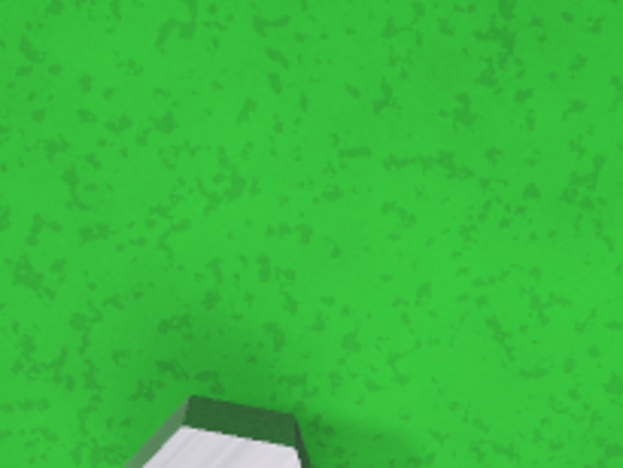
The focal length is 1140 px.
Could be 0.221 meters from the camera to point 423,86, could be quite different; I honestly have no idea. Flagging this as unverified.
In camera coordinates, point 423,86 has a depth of 0.192 meters.
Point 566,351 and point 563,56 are 0.051 meters apart.
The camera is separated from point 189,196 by 0.195 meters.
